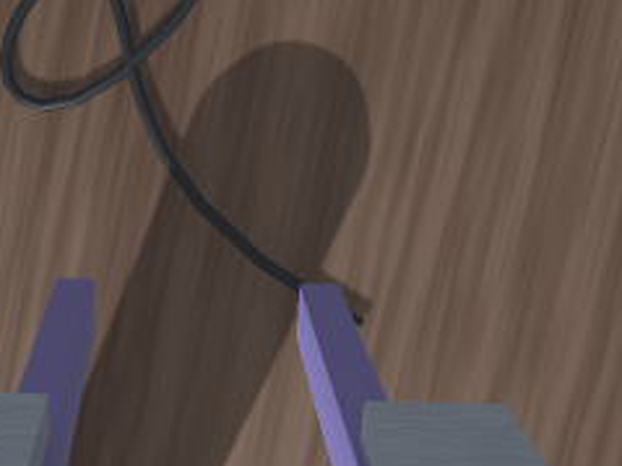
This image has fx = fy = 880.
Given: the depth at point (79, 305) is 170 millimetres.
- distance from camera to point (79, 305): 170 millimetres
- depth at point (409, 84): 387 millimetres
